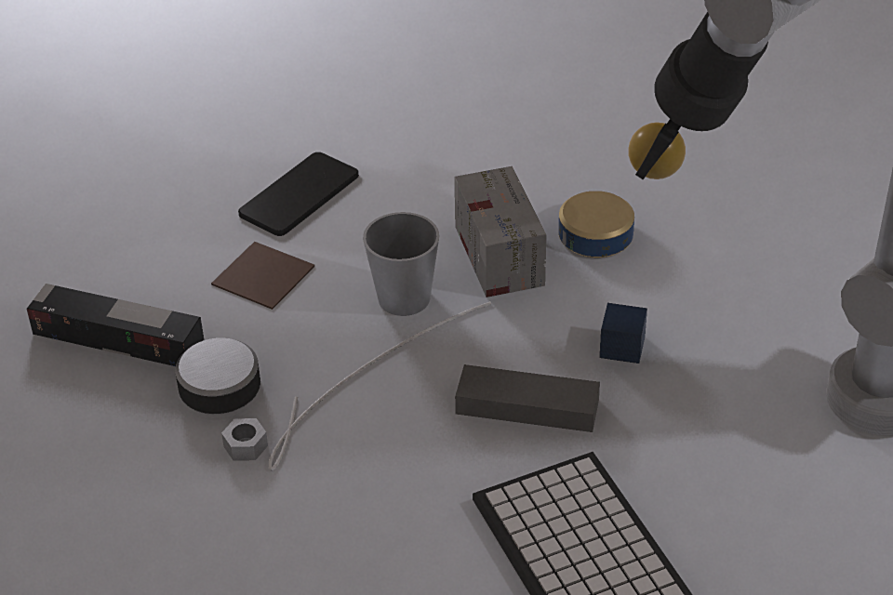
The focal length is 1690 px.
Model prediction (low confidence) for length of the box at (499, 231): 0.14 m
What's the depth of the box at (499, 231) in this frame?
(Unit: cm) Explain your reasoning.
Actual size ≈ 14.6 cm
Opposite edges: (475, 173), (526, 289)
Apparent size = √((526 − 475)² + (289 − 173)²) = 127 px
Depth = focal length × actual size / apparent size = 1690 × 14.6 / 127 = 194.3 cm
